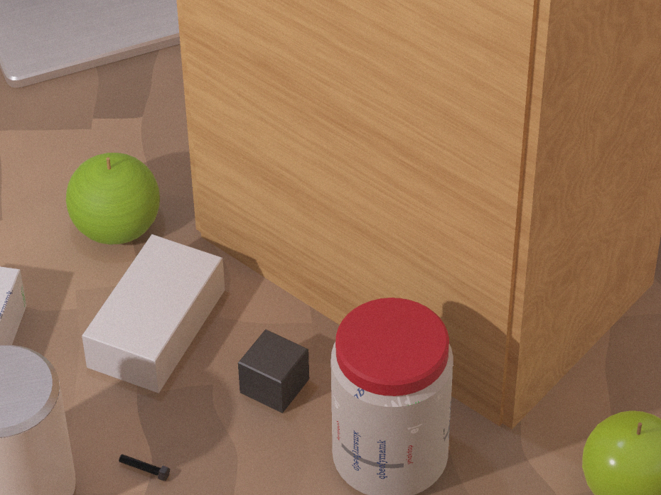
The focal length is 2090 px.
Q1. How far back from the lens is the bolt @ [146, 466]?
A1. That's 140 cm.

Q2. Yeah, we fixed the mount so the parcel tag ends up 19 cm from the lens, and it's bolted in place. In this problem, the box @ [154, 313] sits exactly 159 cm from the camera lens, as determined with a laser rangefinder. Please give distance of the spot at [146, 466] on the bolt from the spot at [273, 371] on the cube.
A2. I get 12 cm.

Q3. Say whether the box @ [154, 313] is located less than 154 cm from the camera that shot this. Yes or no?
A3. No

